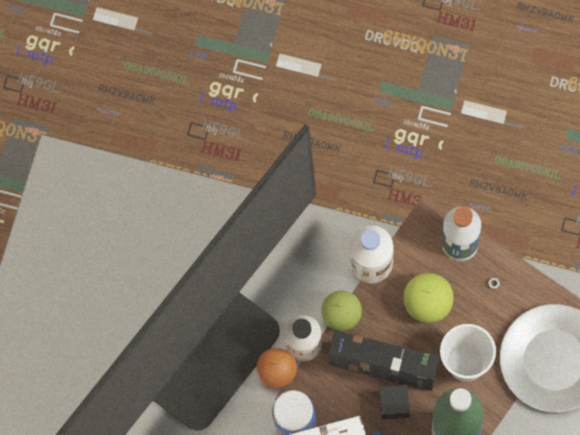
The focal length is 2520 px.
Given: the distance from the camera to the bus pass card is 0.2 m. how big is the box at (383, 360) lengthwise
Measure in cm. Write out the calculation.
Distance from the camera ≈ 388.7 cm
Edge pixels: (329, 347), (436, 373)
Span in pixels = sqrt((436 - 329)^2 + (373 - 347)^2) = 110 px
Actual span = distance from the camera * span in pixels / focal length = 388.7 * 110 / 2520 = 17.0 cm
